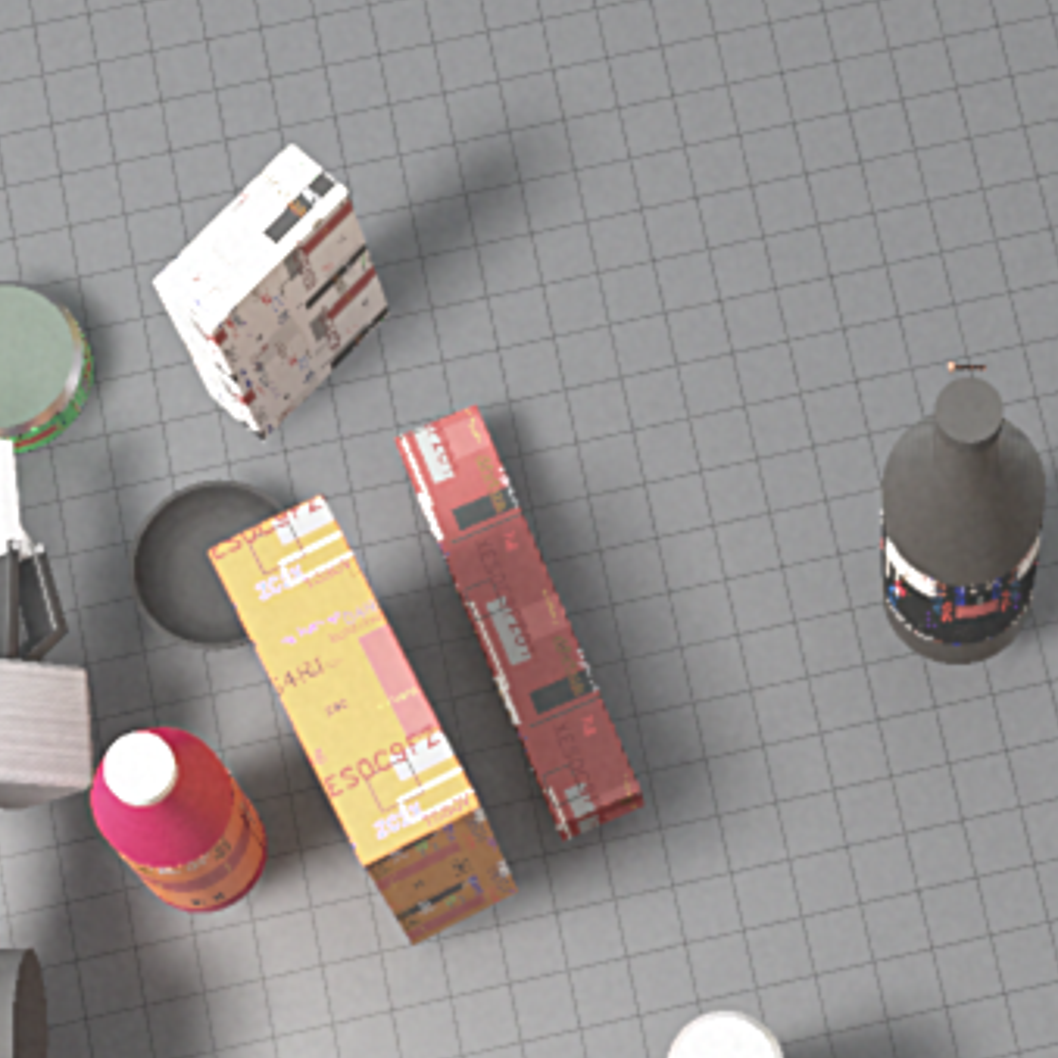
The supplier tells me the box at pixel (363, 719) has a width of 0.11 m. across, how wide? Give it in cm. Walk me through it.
Actual span ≈ 11.0 cm, as given
So the width is 11.0 cm.
